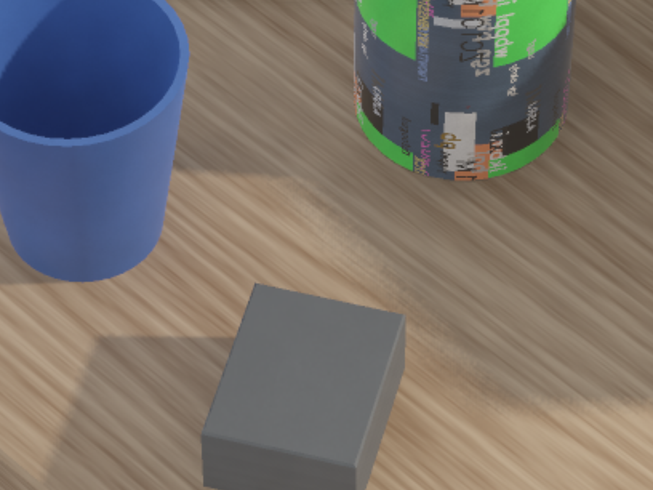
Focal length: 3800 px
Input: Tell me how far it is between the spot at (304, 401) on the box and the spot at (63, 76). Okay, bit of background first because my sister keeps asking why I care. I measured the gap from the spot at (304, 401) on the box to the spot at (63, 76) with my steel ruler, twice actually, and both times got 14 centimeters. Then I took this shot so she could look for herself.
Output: 14 centimeters
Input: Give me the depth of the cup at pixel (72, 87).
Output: about 119 centimeters
